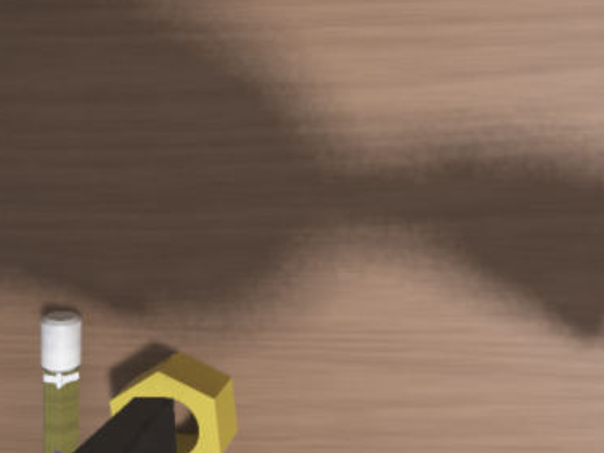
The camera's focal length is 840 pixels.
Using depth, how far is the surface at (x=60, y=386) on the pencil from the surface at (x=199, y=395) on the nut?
That's roughly 37 millimeters.
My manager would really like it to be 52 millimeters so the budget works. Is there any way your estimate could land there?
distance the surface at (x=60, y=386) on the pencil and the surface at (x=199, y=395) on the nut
I get 37 millimeters.
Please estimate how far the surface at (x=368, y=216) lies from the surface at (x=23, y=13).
Somewhere around 93 millimeters.
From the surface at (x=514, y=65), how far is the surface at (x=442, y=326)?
Close to 66 millimeters.
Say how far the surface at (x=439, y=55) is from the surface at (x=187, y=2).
That's roughly 60 millimeters.
